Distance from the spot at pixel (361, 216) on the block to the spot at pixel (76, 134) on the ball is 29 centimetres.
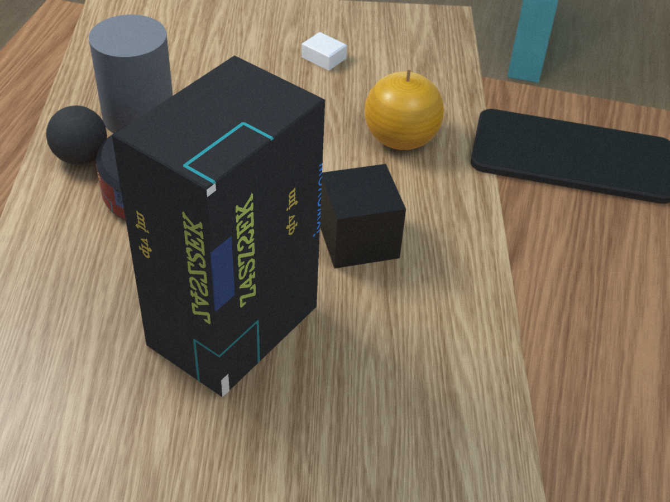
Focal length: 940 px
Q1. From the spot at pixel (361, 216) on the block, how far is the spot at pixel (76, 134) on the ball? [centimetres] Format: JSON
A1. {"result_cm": 29}

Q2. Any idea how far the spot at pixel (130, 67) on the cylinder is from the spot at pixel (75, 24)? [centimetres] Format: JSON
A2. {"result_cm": 24.7}

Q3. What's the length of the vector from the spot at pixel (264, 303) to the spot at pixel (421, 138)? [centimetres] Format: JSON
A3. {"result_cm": 29}

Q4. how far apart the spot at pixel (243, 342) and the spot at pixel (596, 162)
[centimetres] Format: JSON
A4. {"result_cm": 43}

